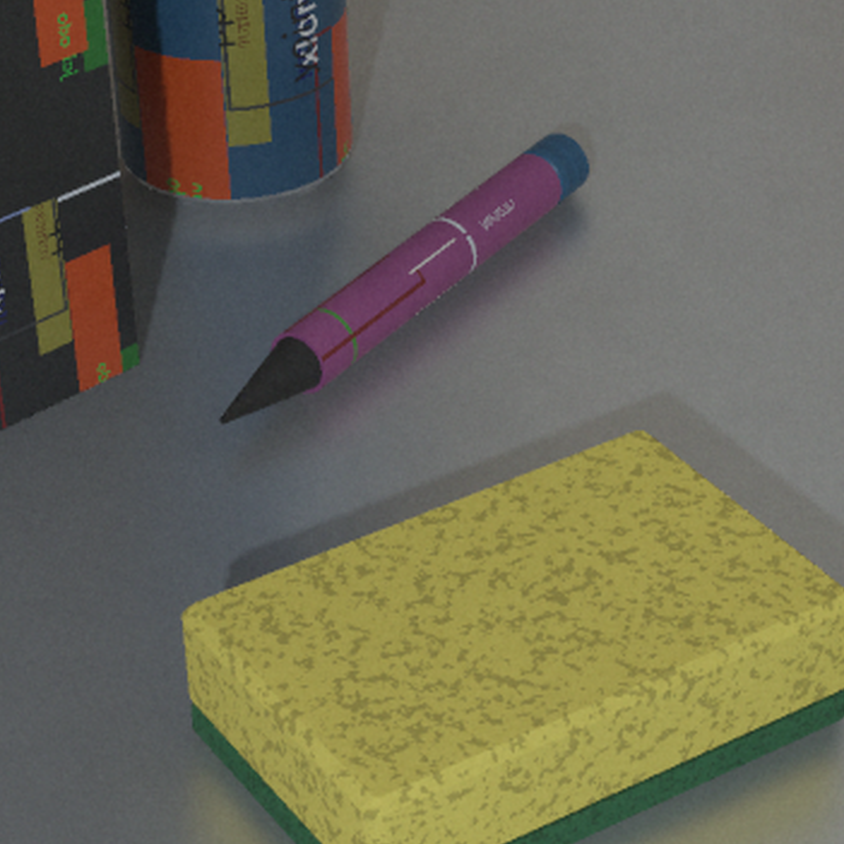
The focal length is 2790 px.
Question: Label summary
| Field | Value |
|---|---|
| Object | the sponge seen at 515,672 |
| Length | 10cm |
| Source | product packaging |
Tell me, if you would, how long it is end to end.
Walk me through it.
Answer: Physical size ≈ 10.0 cm (your figure)
No estimate is needed, so the answer is 10.0 cm.
